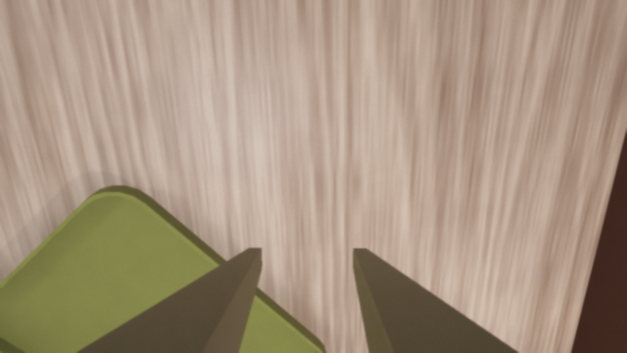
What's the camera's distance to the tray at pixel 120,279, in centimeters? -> 29.7 centimeters.
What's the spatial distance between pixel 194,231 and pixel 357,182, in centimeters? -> 12.6 centimeters.
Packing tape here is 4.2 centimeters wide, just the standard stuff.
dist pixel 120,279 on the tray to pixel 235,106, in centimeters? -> 15.8 centimeters.
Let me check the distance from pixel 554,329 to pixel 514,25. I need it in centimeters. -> 27.4 centimeters.
